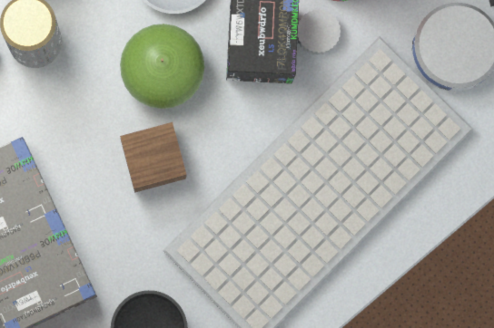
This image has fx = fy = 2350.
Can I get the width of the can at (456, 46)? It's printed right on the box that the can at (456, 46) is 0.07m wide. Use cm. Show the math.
Actual size = 7.0 cm (your figure)
So the width is 7.0 cm.
